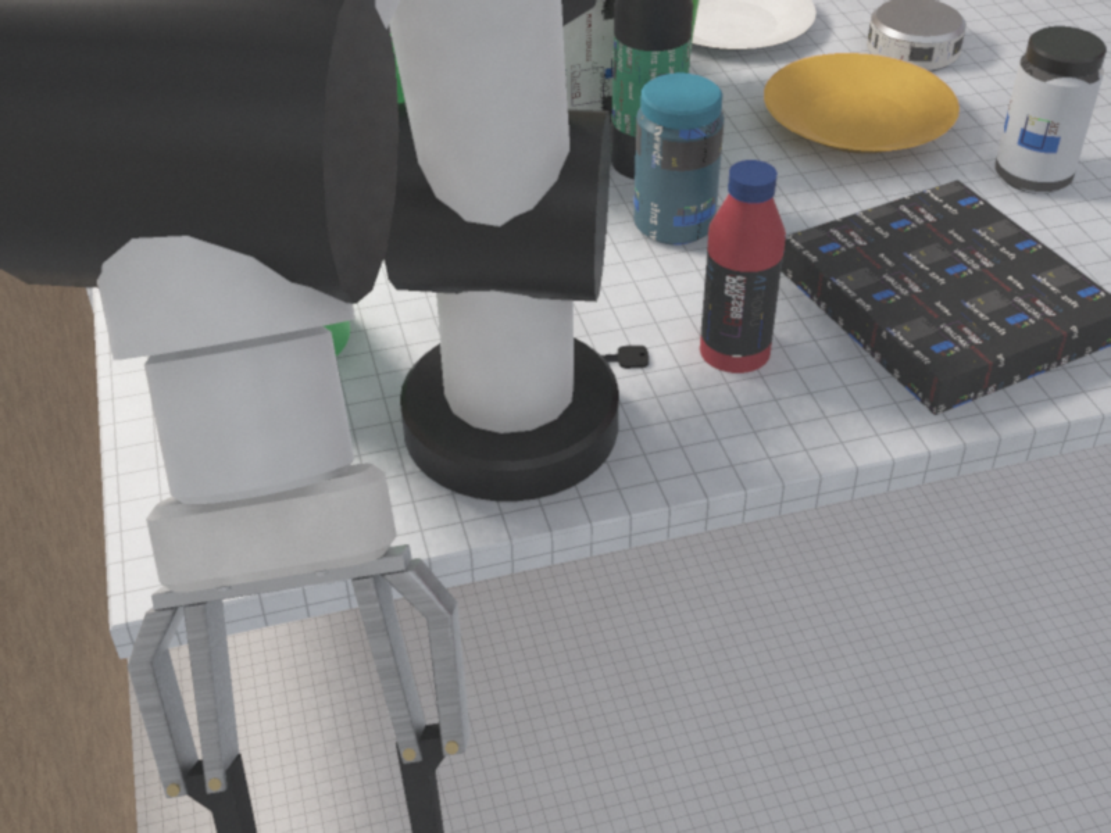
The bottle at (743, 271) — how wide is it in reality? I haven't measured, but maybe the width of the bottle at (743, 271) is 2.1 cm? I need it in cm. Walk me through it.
Depth ≈ 88.4 cm
Endpoints: (706, 263), (780, 269)
Size in pixels = √((780 − 706)² + (269 − 263)²) = 74 px
Focal length ≈ 1370 px
True size = depth × size in pixels ÷ focal length = 88.4 × 74 ÷ 1370 = 4.8 cm
